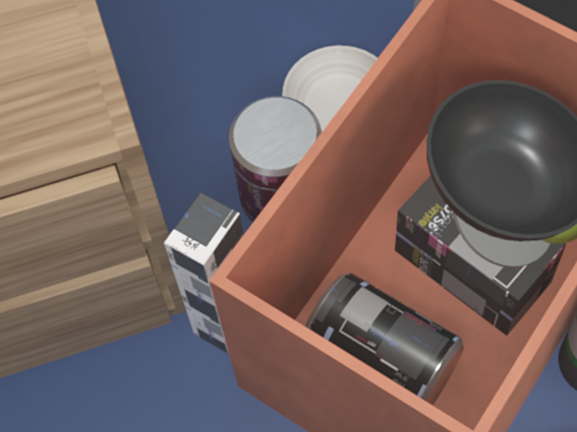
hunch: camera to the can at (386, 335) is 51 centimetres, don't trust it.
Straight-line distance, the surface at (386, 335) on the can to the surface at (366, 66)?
approx 29 centimetres
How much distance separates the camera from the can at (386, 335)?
The can at (386, 335) sits about 90.9 centimetres away.
